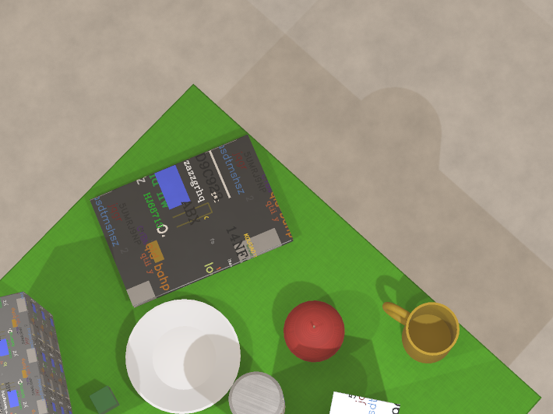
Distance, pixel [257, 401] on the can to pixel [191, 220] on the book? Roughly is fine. 0.3 metres
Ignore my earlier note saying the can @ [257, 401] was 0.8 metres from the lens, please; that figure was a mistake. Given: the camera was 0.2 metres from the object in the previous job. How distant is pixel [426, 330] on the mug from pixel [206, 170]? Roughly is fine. 0.4 metres
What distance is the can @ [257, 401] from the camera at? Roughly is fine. 1.8 metres
